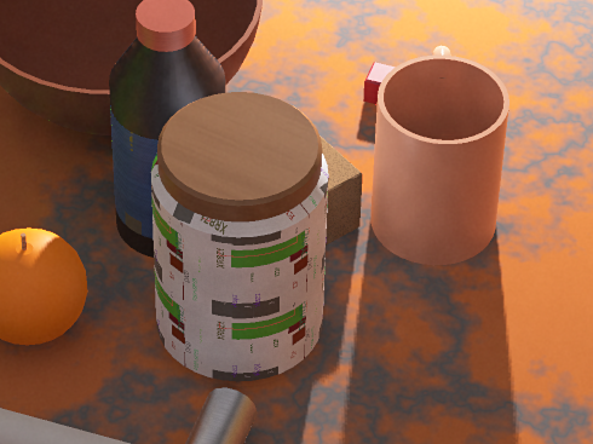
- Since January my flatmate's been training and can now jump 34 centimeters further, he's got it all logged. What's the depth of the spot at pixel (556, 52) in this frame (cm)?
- 141.4 centimetres.
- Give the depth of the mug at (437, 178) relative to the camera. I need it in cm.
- 124.2 centimetres.
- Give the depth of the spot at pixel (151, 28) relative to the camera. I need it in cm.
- 119.5 centimetres.
